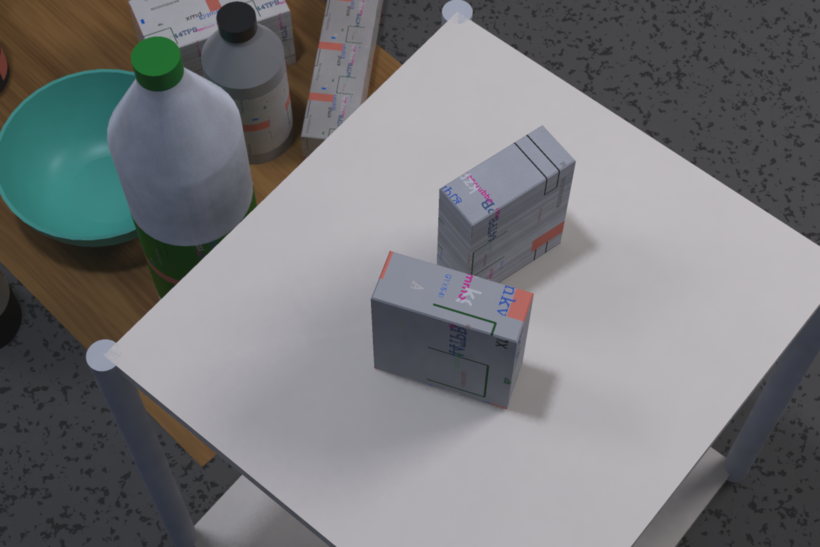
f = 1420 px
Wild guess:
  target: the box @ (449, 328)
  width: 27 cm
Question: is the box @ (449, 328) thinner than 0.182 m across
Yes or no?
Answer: Yes

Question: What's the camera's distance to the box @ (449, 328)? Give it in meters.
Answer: 0.683 m

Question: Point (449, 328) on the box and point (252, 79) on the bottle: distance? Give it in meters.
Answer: 0.472 m

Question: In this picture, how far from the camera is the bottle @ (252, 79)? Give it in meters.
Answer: 1.097 m

